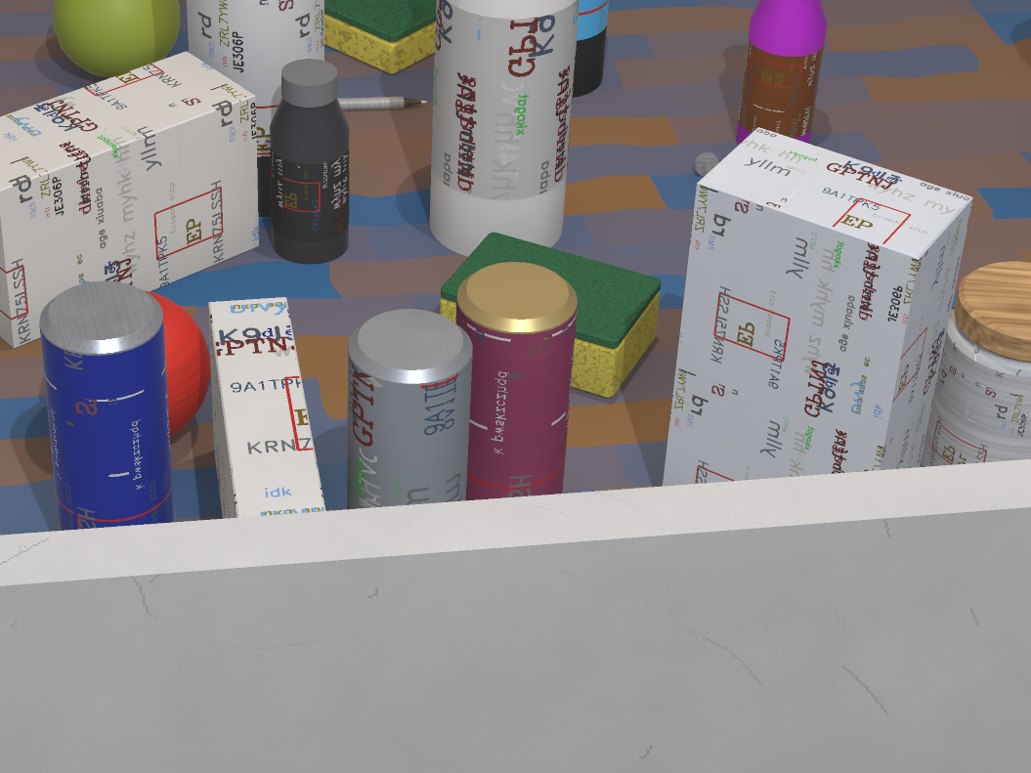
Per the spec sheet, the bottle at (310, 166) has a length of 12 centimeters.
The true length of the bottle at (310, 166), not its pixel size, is 12 centimeters.
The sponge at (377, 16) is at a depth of 147 centimeters.
